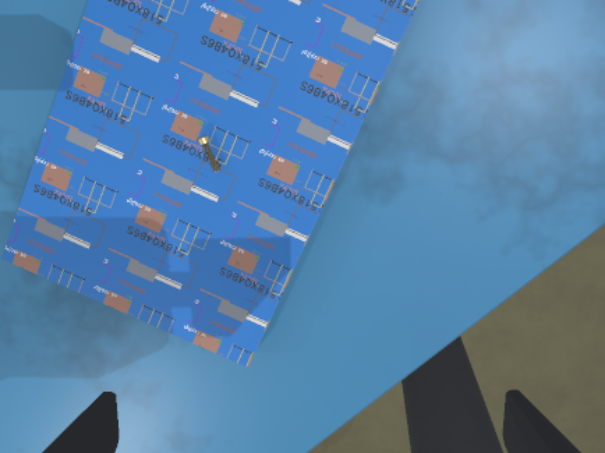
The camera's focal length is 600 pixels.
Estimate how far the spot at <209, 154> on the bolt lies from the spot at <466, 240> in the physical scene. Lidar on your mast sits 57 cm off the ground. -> 16 cm.
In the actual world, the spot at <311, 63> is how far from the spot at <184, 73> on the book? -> 7.1 cm.
